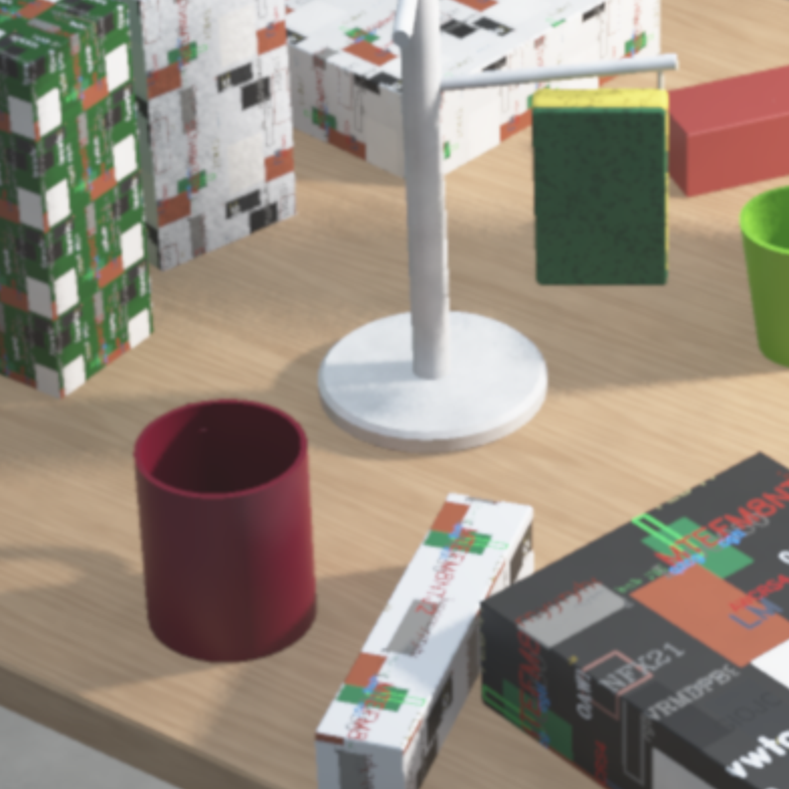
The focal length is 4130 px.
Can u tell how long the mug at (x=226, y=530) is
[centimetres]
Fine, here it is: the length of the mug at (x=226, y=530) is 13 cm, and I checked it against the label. 13 cm.
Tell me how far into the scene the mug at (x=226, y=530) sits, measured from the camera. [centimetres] About 197 cm.
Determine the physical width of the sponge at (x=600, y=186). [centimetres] About 7 cm.
